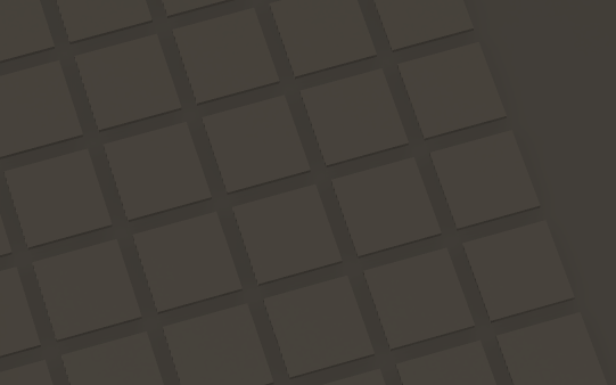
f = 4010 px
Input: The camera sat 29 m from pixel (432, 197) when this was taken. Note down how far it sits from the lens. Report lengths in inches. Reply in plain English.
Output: 29 m can't be right. It looks like about 29 inches.
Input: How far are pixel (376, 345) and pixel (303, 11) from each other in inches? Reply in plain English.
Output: Somewhere around 2.7 inches.
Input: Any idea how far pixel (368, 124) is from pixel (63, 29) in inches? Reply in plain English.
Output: approx 2.4 inches
